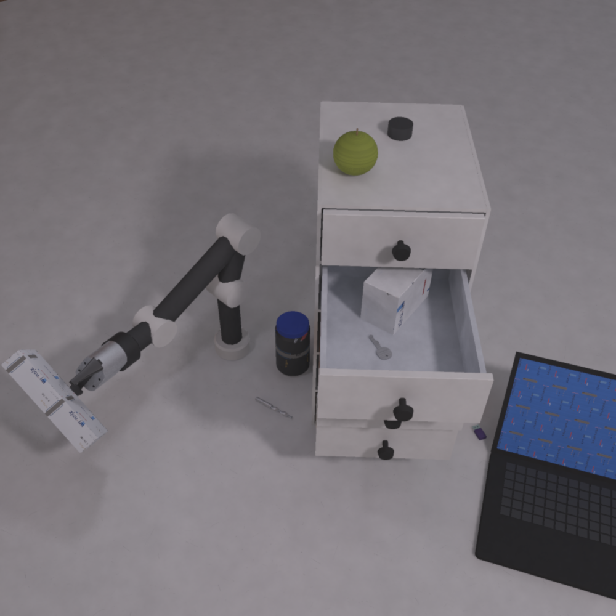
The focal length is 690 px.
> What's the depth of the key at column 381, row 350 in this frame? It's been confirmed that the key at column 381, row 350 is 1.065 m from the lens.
1.065 m
